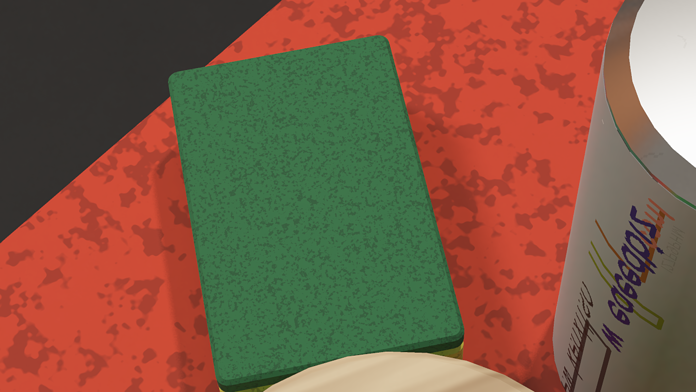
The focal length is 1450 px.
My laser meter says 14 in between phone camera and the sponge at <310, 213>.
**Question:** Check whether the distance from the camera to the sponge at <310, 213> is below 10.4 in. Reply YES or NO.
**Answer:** NO

